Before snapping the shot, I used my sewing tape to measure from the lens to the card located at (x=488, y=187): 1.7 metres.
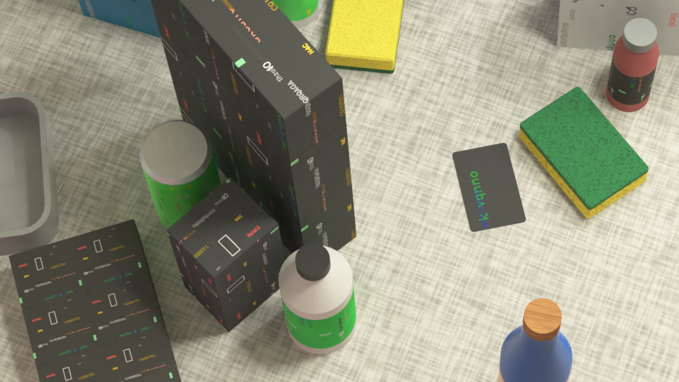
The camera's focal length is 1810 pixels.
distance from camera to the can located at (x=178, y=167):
1.59 metres
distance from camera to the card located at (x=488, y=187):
1.7 metres
